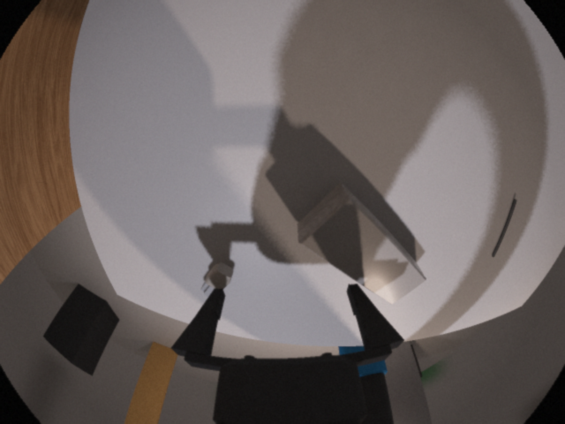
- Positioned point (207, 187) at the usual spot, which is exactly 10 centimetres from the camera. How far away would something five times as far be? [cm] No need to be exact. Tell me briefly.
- It works out to 50 centimetres.
